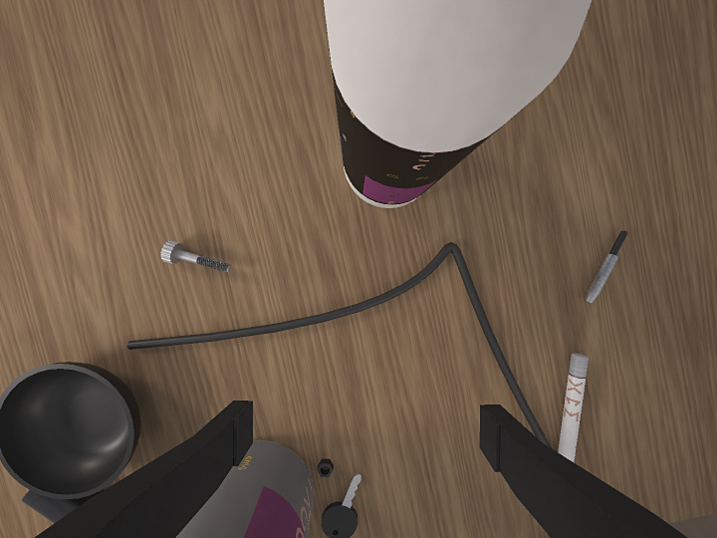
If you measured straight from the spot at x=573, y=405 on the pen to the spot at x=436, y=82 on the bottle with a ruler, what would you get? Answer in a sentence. In the real scene, the spot at x=573, y=405 on the pen and the spot at x=436, y=82 on the bottle are separated by 9 inches, point to point.
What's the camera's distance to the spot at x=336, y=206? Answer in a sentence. The camera sees the spot at x=336, y=206 at a depth of 7.9 inches.
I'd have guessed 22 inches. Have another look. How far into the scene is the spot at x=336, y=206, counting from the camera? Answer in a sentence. The range from the camera to the spot at x=336, y=206 is 7.9 inches.
